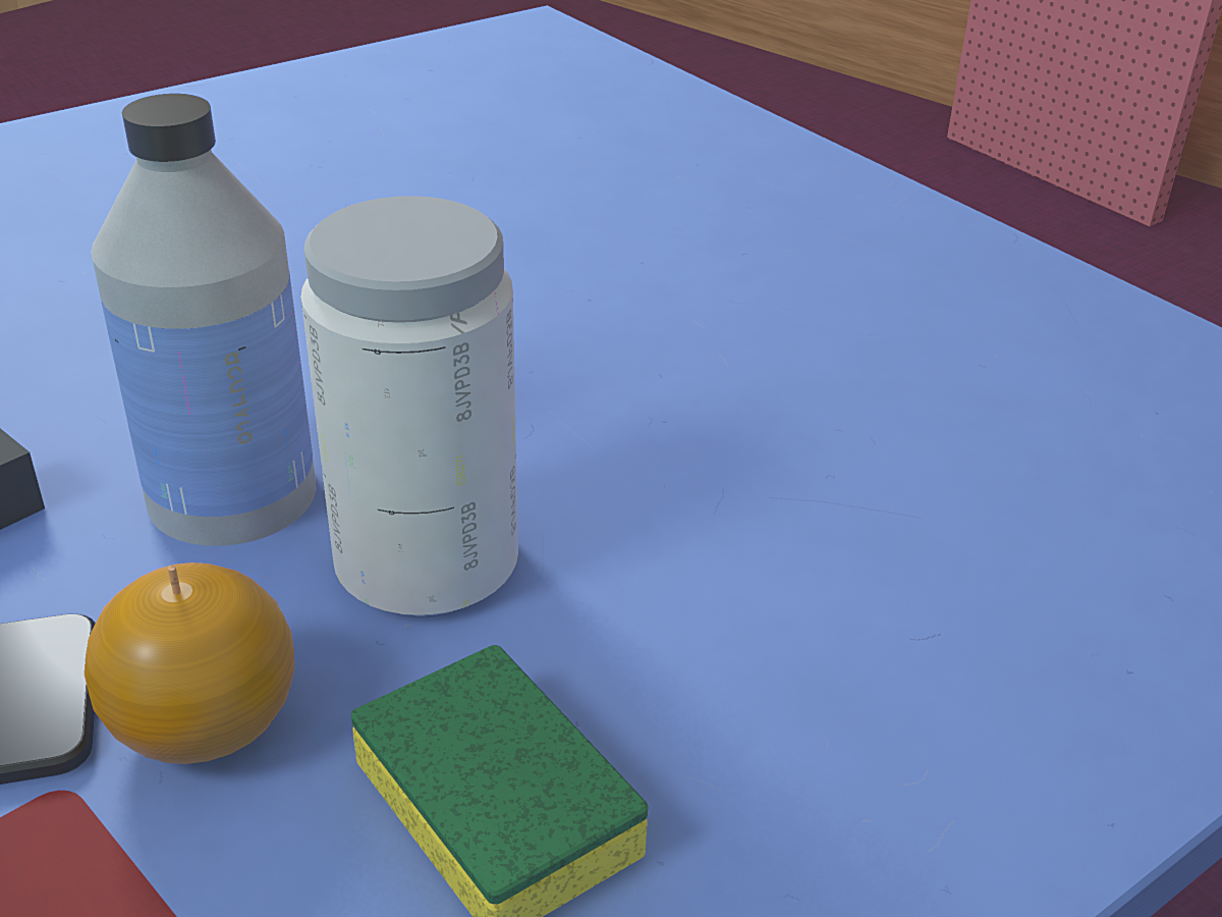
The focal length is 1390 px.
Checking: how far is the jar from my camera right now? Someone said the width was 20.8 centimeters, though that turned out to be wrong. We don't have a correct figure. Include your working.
True span ≈ 6.9 cm
Endpoints: (314, 408), (514, 403)
Span in the image = √((514 − 314)² + (408 − 403)²) = 200 px
Distance from the camera = focal length × true span / span in the image = 1390 × 6.9 / 200 = 48.0 cm
